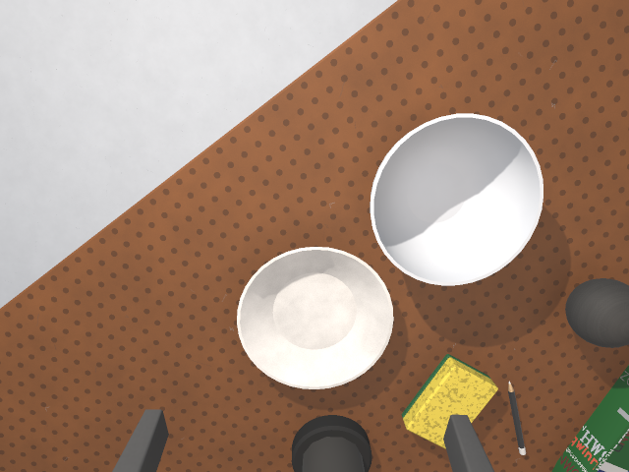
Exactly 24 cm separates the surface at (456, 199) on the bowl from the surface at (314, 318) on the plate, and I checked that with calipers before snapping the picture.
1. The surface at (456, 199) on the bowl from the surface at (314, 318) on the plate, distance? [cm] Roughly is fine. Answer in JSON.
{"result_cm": 24}
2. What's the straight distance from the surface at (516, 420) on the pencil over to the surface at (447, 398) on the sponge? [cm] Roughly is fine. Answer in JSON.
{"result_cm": 13}
